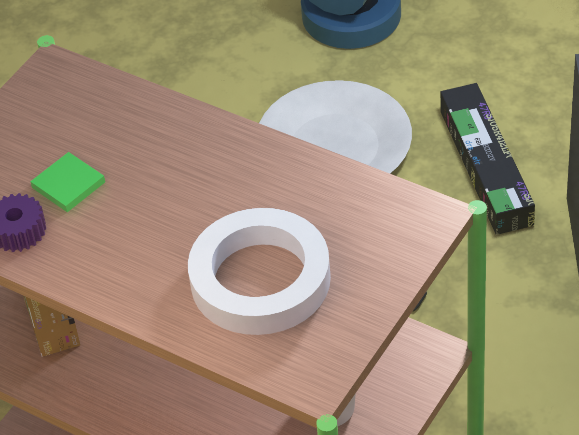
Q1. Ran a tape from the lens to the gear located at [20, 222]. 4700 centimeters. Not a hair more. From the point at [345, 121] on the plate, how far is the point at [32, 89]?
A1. 57 centimeters

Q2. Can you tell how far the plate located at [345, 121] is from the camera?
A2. 220 centimeters

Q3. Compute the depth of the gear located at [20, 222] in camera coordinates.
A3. About 158 centimeters, going by the photo. Is 4700 centimeters a typo?

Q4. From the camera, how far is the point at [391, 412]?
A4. 168 centimeters

